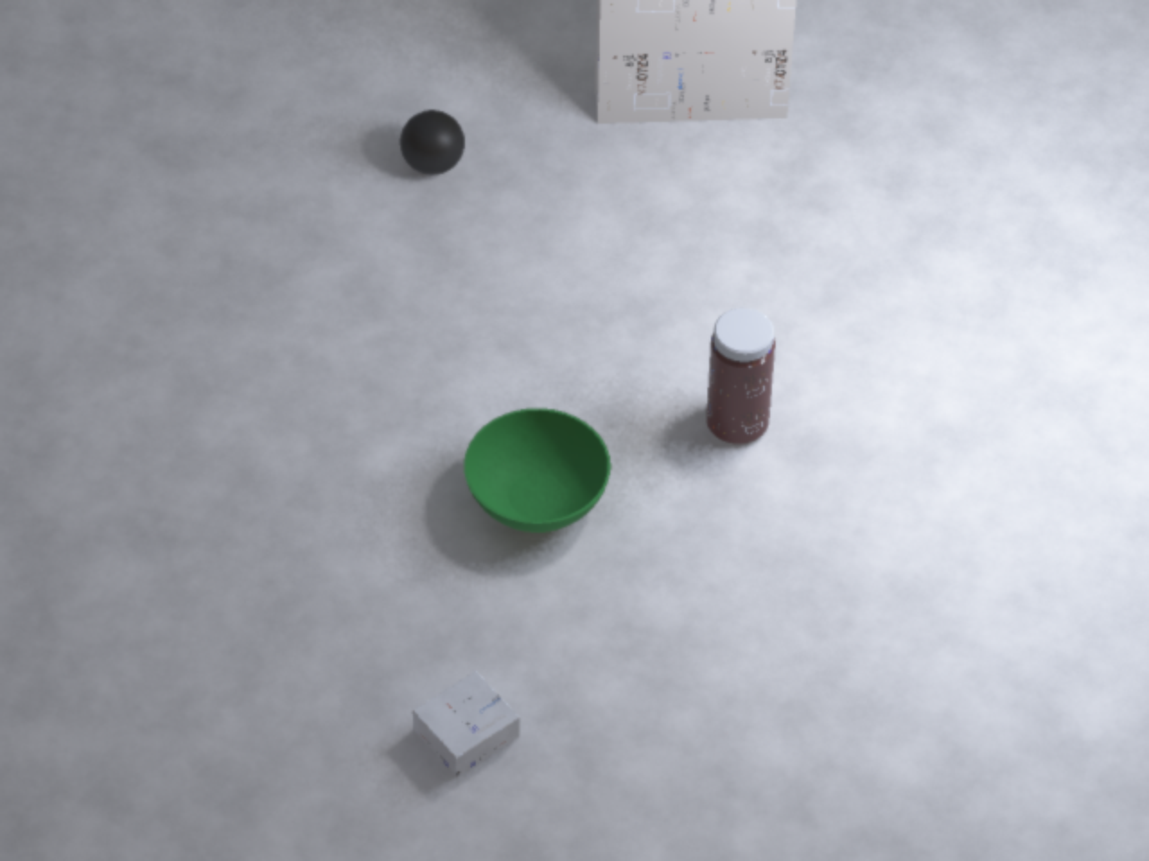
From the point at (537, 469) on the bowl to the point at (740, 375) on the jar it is 22 centimetres.
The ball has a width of 6 centimetres.
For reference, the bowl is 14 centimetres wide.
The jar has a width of 6 centimetres.
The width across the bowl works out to 14 centimetres.
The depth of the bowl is 382 centimetres.
